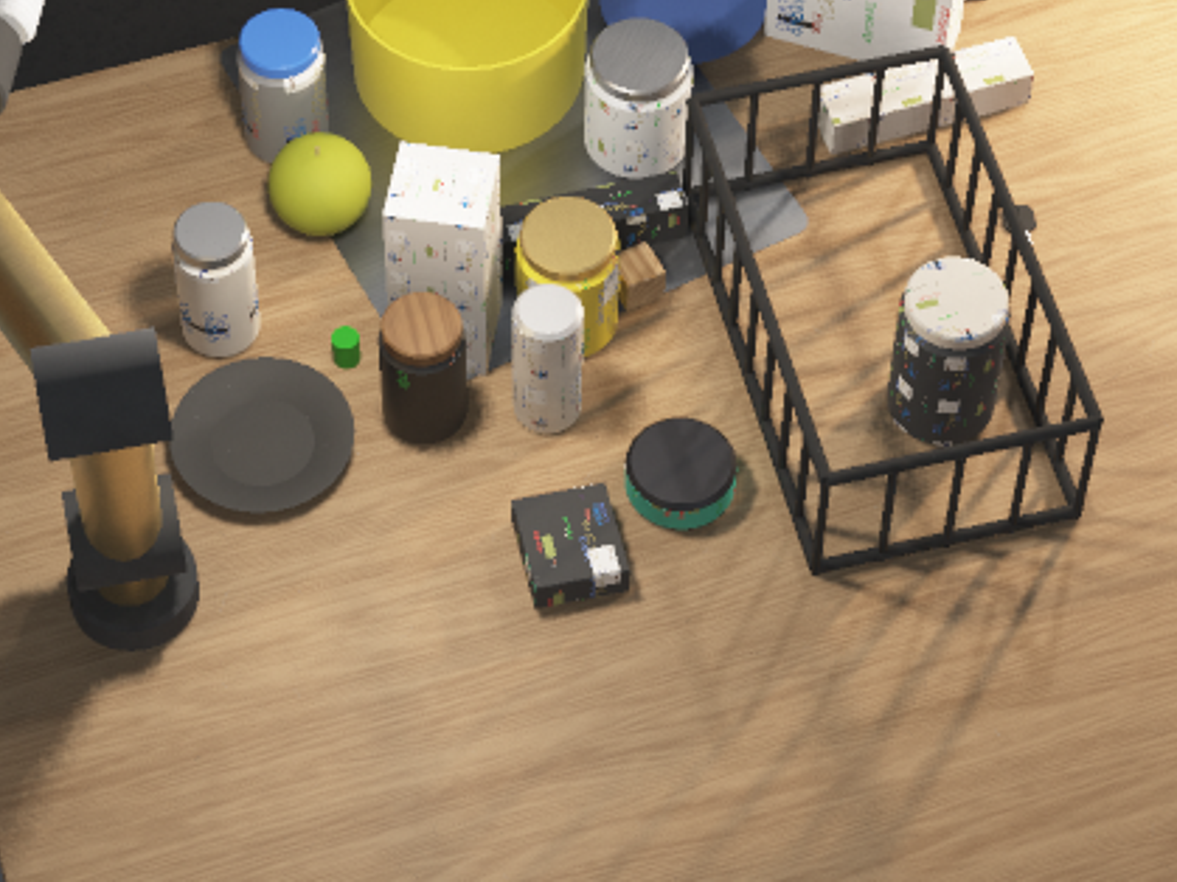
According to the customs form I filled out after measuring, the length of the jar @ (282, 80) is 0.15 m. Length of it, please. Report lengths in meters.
0.15 m

